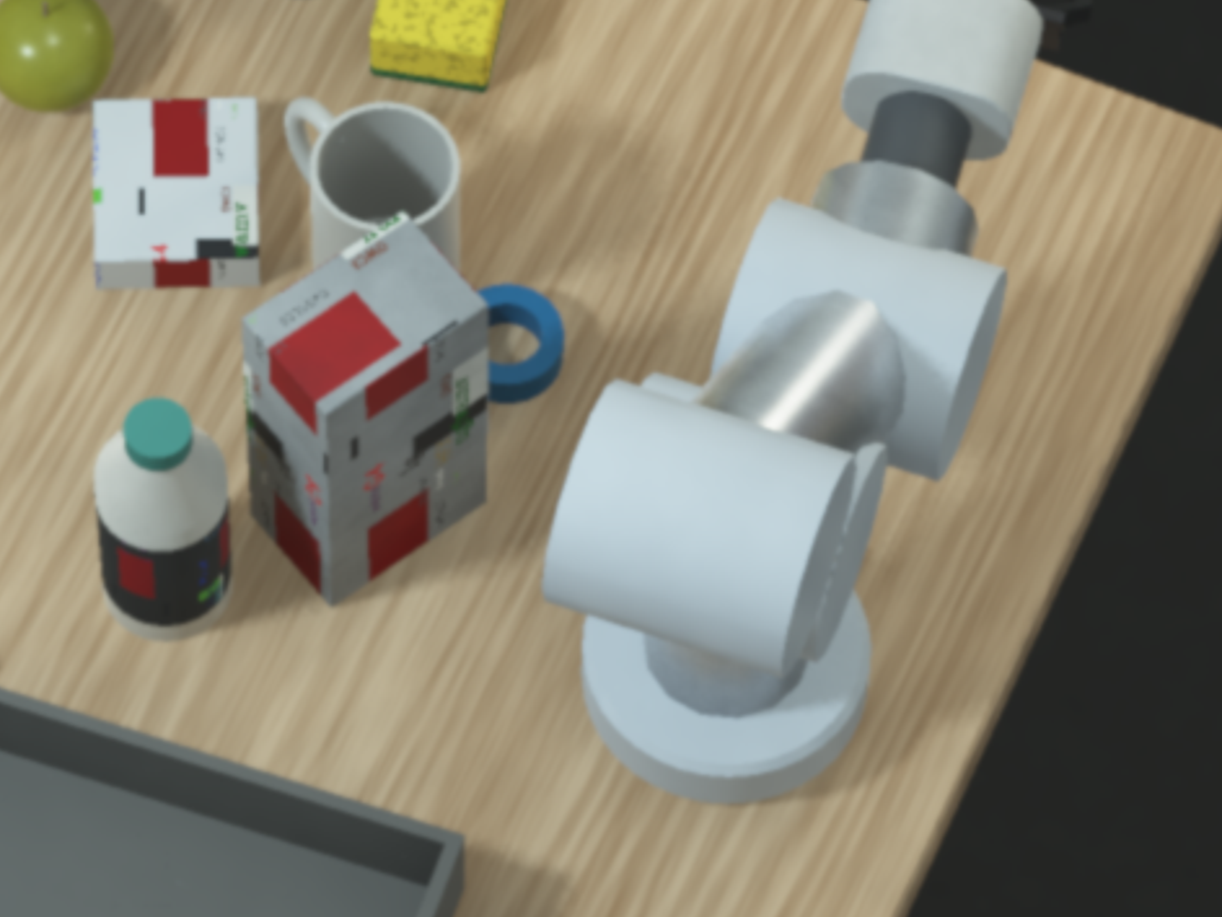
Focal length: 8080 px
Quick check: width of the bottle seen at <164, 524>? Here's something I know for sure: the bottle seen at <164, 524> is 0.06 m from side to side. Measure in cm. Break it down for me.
Real size ≈ 6.0 cm (from the question)
No estimate is needed, so the answer is 6.0 cm.
